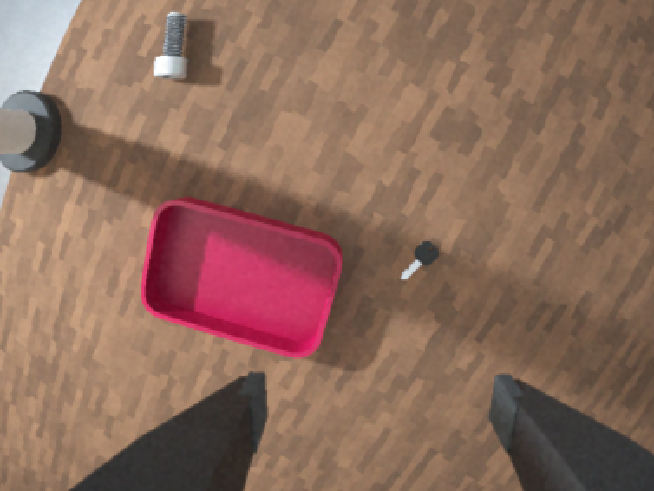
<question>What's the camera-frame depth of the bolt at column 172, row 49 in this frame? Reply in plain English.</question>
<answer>About 16.1 in.</answer>
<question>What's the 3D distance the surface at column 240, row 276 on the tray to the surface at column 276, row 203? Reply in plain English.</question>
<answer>About 3.2 in, straight-line.</answer>
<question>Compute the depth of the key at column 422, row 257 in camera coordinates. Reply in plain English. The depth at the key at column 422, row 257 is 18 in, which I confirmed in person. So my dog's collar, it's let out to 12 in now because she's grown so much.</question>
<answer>Based on your figure, 18 in.</answer>
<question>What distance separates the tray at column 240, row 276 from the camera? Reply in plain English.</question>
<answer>Depth: 18.6 in.</answer>
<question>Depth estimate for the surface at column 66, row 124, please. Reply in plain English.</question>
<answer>18 in from the camera.</answer>
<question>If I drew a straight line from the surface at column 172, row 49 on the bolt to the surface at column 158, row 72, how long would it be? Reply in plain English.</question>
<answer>I get 1 in.</answer>
